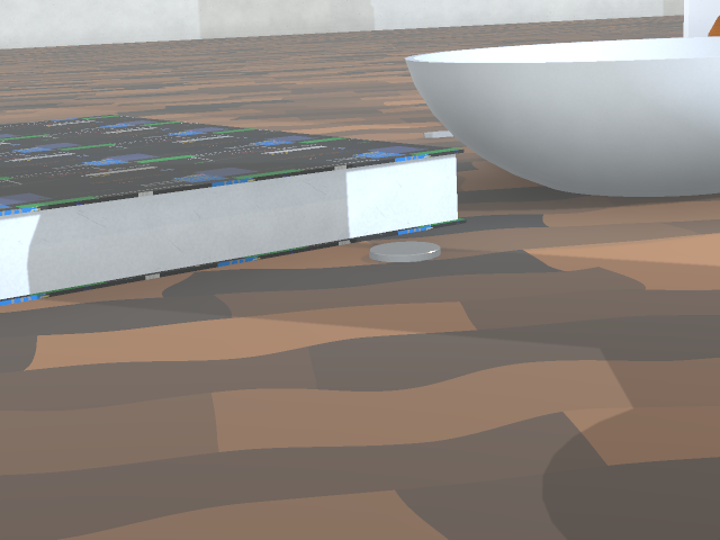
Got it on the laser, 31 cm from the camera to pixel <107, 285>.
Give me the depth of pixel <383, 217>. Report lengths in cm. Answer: About 36 cm.
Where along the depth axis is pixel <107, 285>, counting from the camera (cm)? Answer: 31 cm.
